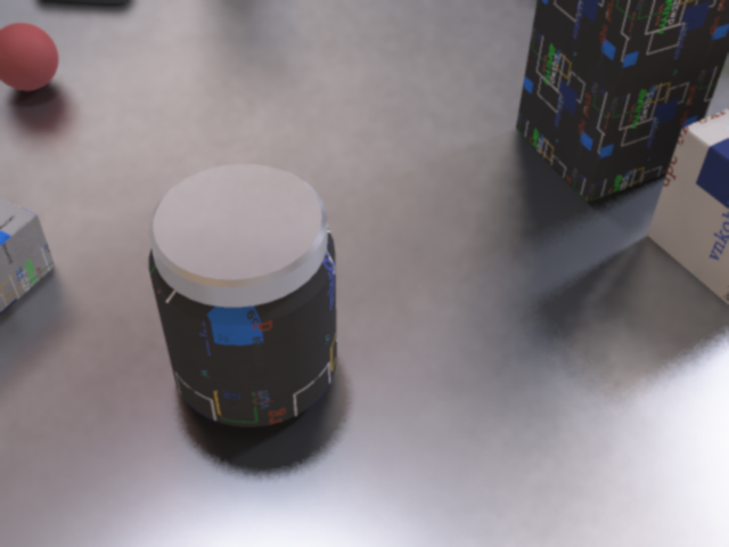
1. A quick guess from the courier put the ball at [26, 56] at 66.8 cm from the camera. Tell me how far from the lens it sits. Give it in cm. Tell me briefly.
About 53.9 cm from the camera.
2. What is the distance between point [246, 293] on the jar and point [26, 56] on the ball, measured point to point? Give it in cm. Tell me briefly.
Around 29.1 cm, point to point.
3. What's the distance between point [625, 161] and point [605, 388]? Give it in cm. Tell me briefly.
The distance is about 13.9 cm.
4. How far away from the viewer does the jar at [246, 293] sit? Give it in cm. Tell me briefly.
I'd say 33.5 cm.
